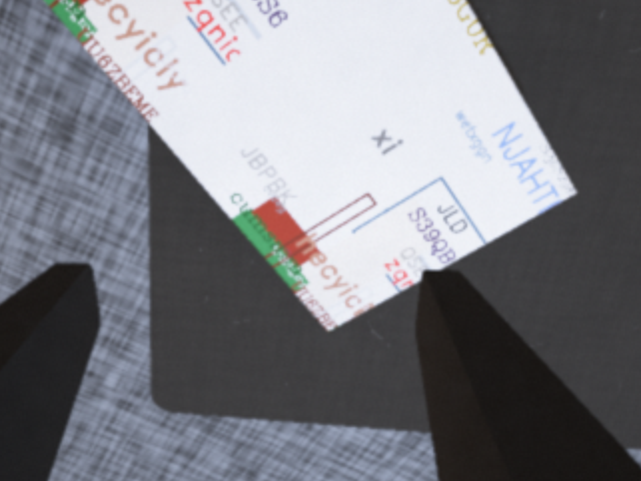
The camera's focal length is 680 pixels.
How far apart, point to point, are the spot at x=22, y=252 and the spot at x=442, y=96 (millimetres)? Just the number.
276
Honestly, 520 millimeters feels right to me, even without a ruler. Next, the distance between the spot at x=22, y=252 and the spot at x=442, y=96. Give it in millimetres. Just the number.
276
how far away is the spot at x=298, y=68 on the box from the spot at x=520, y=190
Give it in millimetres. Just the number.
121
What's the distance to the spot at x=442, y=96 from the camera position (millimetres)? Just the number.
304
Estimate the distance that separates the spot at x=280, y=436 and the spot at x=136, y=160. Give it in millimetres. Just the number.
236
